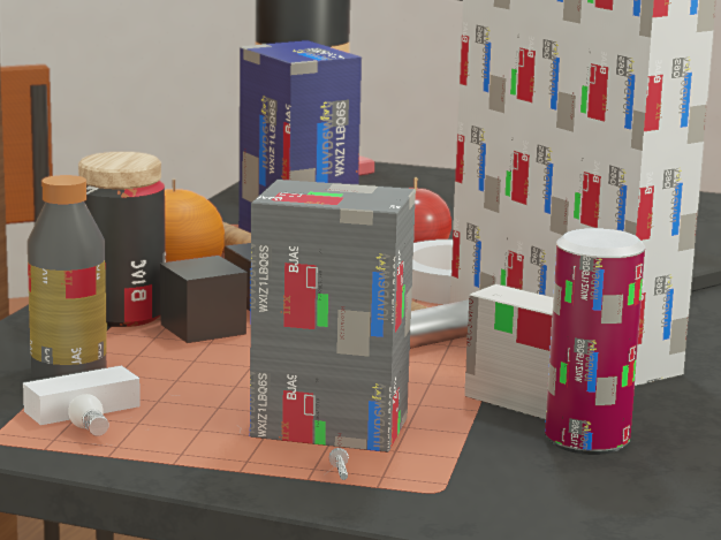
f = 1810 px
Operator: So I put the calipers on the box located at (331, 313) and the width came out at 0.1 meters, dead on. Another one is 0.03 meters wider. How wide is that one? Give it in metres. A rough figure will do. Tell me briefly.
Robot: It works out to 0.13 meters.
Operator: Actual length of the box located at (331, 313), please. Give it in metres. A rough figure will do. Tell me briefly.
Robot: It's 0.16 meters long.
